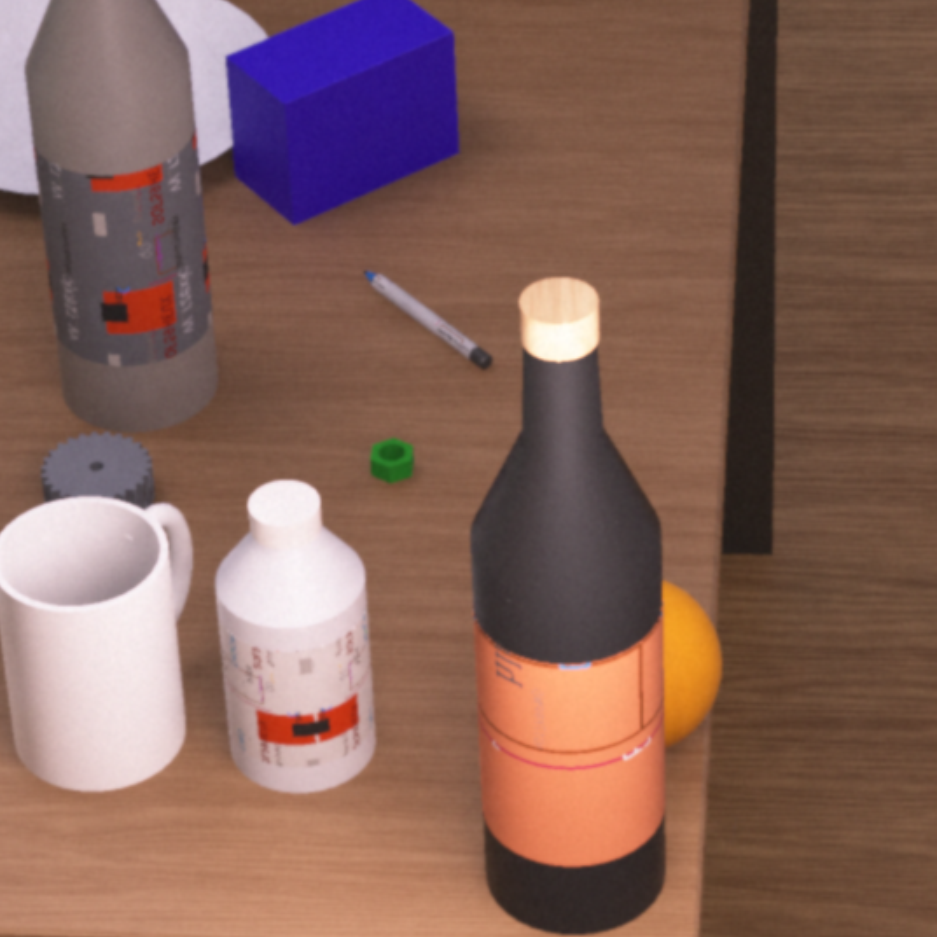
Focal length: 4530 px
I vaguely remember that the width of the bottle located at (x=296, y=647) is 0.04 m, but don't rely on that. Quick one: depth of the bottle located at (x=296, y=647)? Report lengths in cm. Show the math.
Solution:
Actual span ≈ 6.2 cm
Edges: (221, 641), (367, 631)
Span in the image = √((367 − 221)² + (641 − 631)²) = 146 px
Depth = focal length × actual span ÷ span in the image = 4530 × 6.2 ÷ 146 = 192.4 cm
